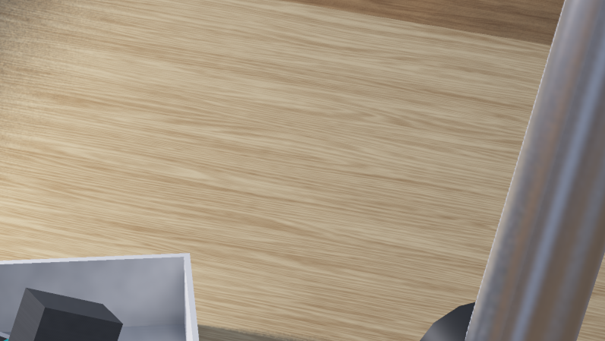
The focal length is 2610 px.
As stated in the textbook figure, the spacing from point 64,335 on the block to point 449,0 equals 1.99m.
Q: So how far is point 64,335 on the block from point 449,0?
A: 1.99m
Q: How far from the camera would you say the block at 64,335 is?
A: approximately 2.08m
